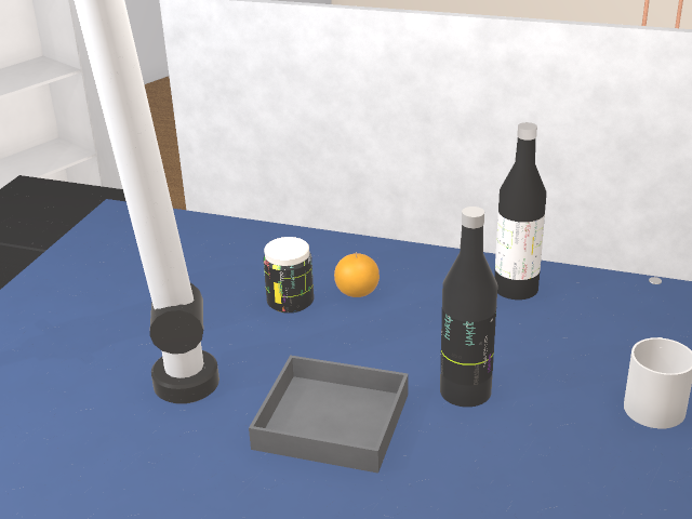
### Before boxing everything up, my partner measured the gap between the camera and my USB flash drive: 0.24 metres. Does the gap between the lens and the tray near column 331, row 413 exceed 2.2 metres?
No

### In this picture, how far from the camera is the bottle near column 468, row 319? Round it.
1.3 metres.

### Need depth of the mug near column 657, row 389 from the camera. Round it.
The depth is 1.3 metres.

